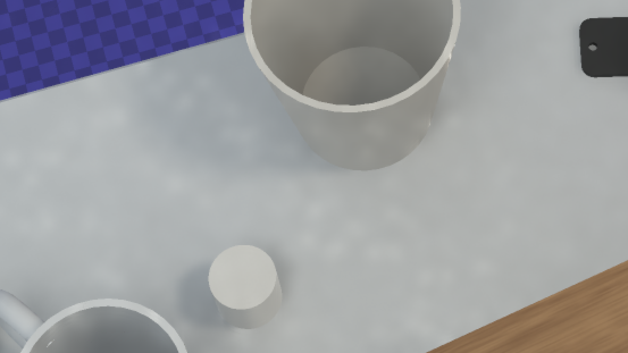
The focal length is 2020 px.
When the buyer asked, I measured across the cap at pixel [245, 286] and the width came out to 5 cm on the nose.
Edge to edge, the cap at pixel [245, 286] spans 5 cm.
